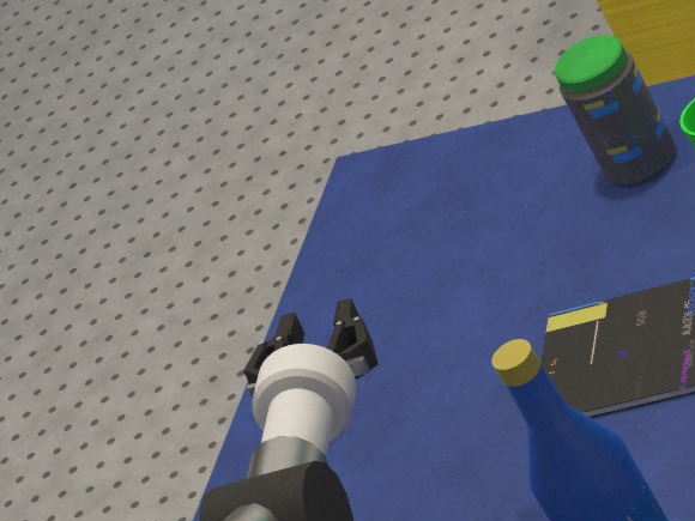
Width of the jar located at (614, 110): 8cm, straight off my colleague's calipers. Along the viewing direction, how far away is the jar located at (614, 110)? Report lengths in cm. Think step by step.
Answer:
Real span = 8.0 cm (given)
Opposite edges: (579, 127), (649, 92)
Span in the image = √((649 - 579)² + (127 - 92)²) = 78 px
Focal length ≈ 2520 px
Distance from the camera = focal length · real span / span in the image = 2520 · 8.0 / 78 = 258.5 cm
